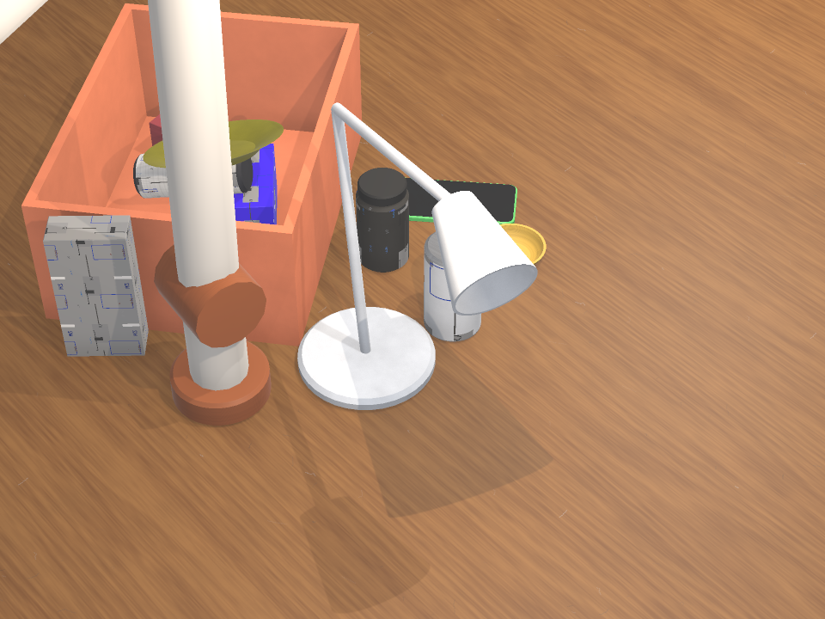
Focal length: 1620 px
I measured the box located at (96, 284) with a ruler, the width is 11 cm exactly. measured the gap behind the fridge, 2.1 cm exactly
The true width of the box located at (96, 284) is 11 cm.
